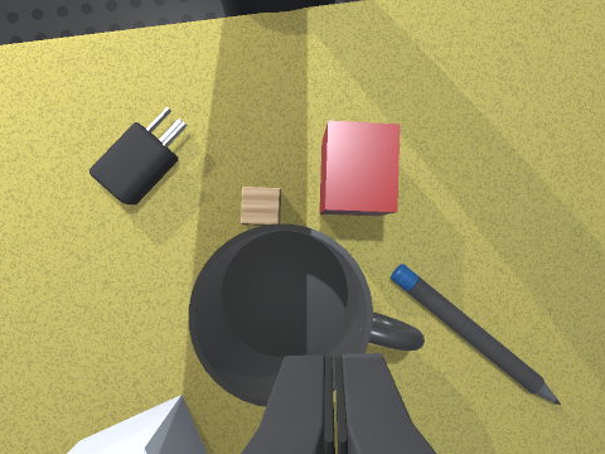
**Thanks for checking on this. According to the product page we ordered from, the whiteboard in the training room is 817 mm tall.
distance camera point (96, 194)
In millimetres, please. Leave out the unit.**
308

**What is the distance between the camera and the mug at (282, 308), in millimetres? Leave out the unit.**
305

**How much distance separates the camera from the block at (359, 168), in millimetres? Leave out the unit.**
253

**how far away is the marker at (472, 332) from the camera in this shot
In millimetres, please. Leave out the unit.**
298

